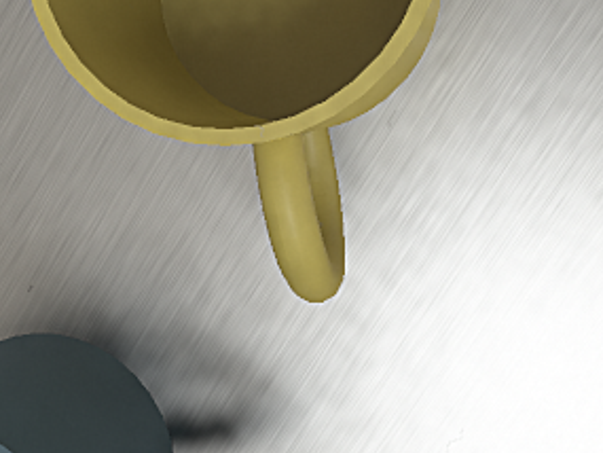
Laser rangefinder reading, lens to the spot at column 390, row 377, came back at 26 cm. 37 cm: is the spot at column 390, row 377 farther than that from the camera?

Nope.

